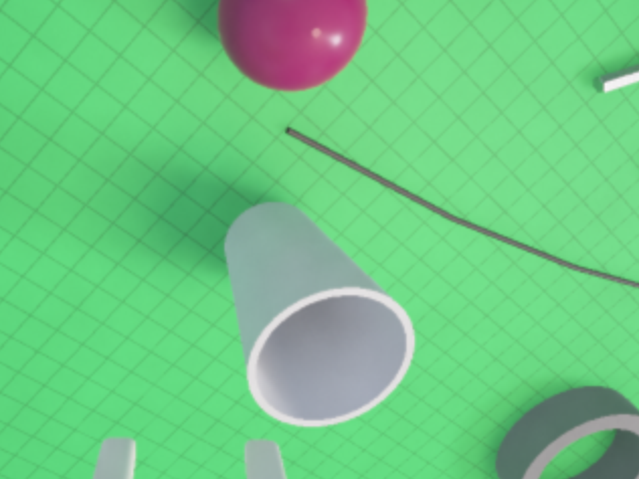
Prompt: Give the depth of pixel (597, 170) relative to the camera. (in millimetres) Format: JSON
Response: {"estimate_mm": 361}

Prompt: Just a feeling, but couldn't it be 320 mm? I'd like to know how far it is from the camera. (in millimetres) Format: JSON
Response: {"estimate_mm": 361}

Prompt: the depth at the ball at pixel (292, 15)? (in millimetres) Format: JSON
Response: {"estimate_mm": 204}

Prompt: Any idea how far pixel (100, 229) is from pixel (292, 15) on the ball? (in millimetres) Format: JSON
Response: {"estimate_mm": 140}

